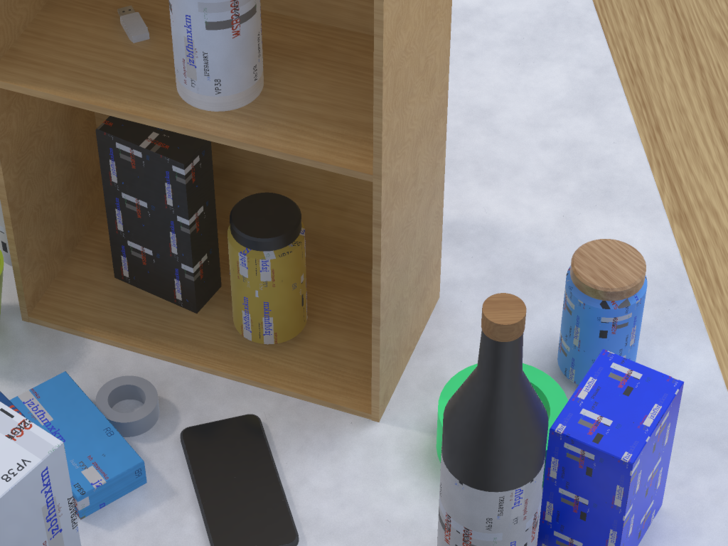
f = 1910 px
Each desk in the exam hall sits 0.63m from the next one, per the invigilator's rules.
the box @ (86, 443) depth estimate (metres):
1.57
